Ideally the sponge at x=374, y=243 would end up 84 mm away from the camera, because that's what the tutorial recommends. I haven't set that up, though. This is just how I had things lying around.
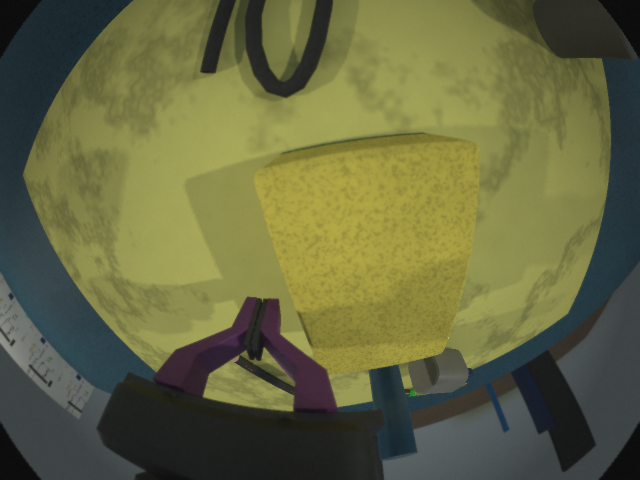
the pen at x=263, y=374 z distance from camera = 160 mm
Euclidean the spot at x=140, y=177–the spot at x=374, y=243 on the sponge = 116 mm
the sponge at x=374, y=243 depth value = 63 mm
